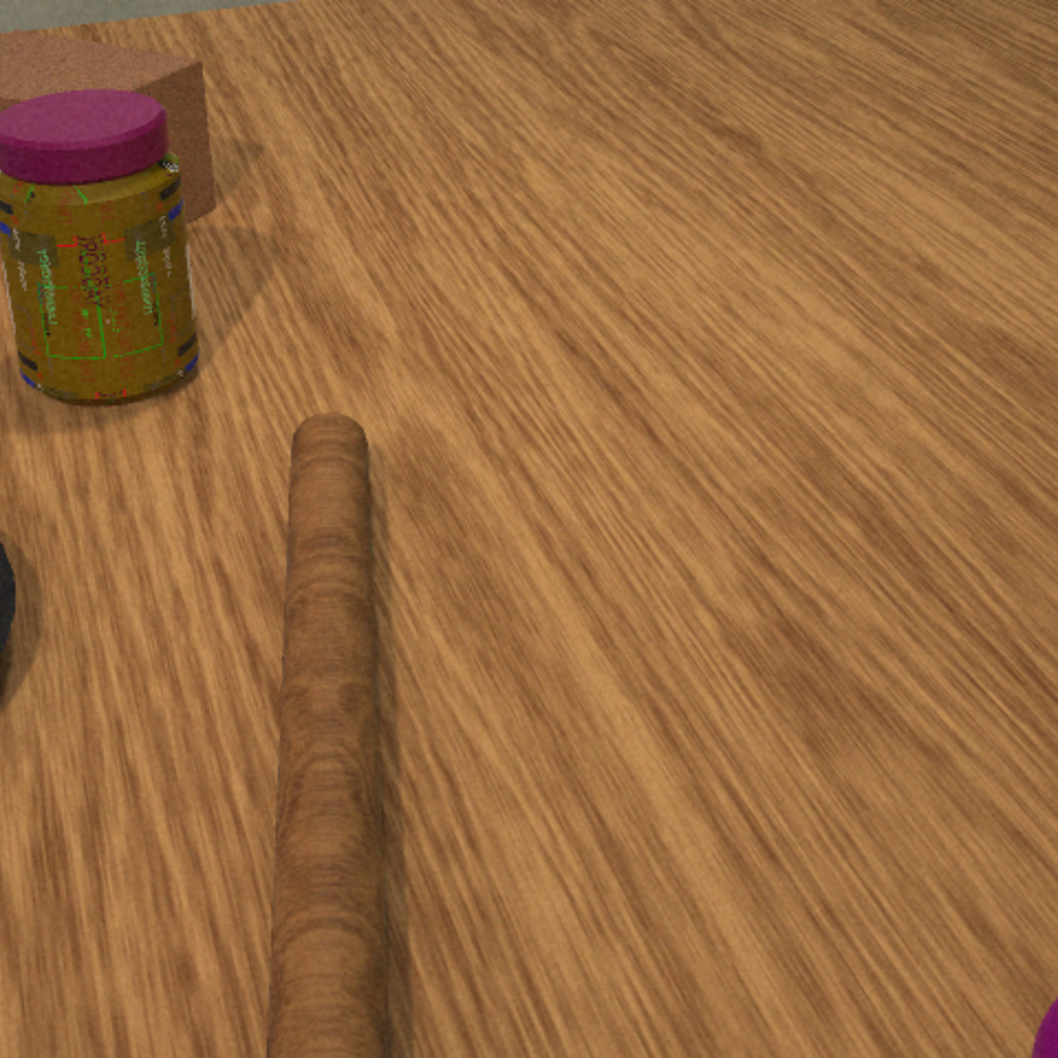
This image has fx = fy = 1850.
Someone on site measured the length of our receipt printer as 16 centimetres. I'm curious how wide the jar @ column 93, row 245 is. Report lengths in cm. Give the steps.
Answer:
Depth ~ 63.8 cm
Opposite edges: (2, 262), (185, 233)
Apparent span = sqrt((185 - 2)**2 + (262 - 233)**2) = 185 px
Actual span = depth * apparent span / focal length = 63.8 * 185 / 1850 = 6.4 cm
